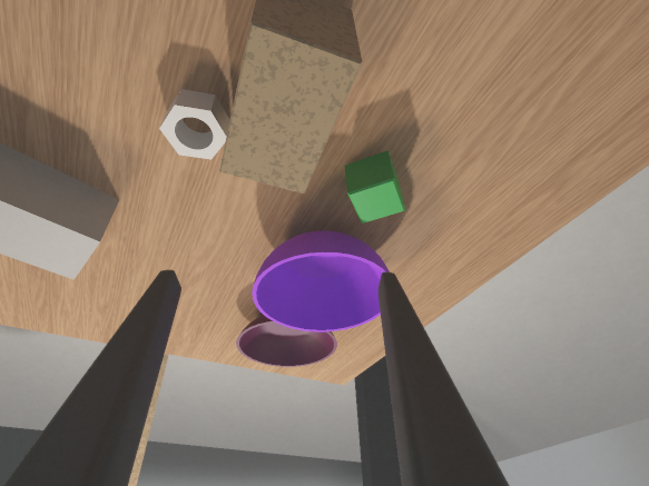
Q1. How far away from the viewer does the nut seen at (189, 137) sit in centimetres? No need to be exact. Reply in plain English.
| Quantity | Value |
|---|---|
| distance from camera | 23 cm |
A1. That's 23 cm.

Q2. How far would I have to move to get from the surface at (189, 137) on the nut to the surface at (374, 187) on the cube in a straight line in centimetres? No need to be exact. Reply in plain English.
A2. It comes to 11 cm.

